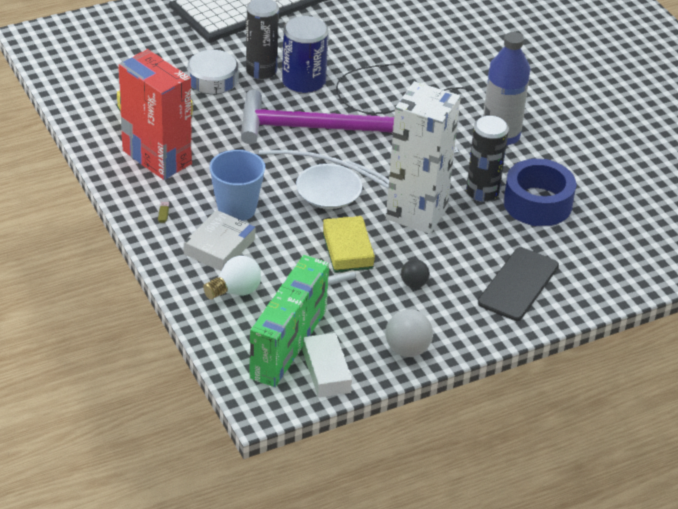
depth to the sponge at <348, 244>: 2.62 meters.
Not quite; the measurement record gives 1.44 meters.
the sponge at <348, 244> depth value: 1.44 meters.
